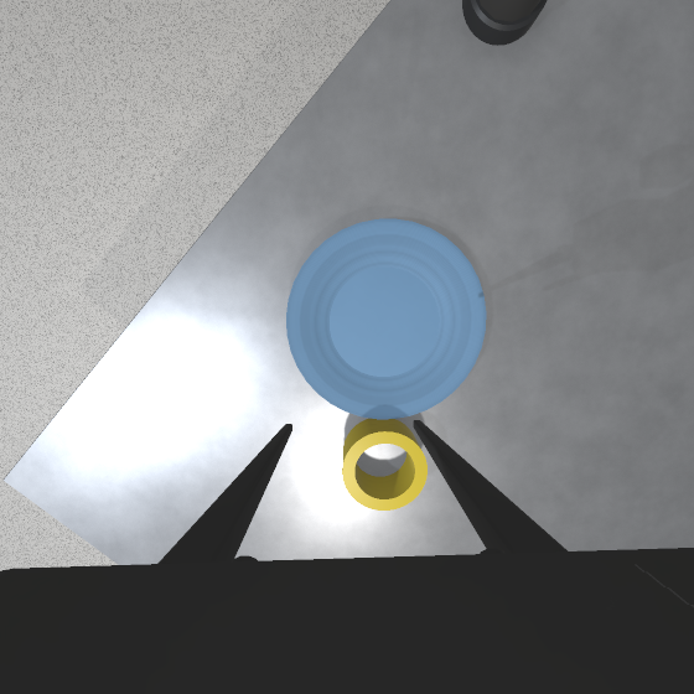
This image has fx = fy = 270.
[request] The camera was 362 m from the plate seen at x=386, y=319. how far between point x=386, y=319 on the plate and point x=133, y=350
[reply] about 345 mm
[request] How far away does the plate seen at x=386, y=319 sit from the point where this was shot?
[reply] 362 m can't be right. It looks like about 362 mm.
